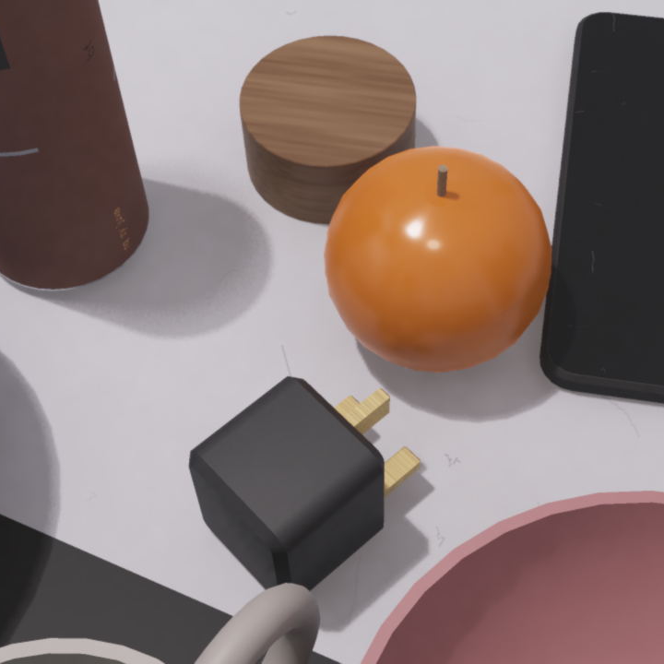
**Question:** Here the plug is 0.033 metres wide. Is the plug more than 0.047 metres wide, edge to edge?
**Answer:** no

